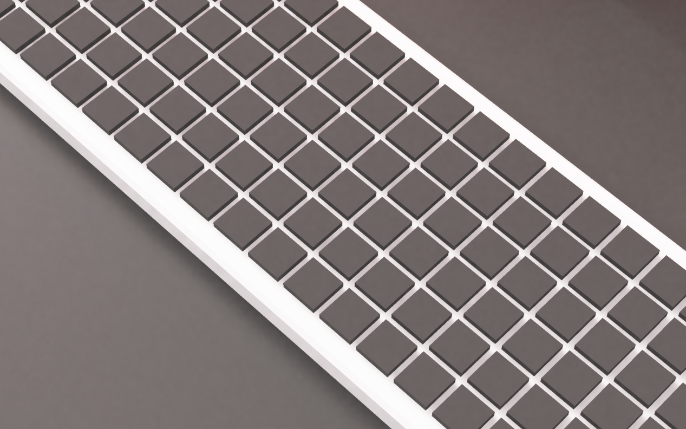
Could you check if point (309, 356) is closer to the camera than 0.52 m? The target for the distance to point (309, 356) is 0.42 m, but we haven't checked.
no
